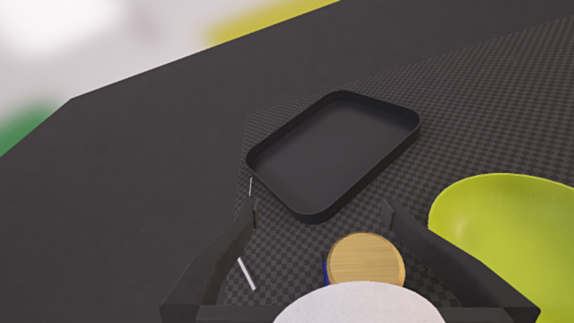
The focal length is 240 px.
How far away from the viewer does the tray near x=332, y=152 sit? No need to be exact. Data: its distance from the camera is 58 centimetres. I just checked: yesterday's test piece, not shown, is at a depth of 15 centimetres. 58 centimetres.
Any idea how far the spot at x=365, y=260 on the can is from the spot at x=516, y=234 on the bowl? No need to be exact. 27 centimetres.
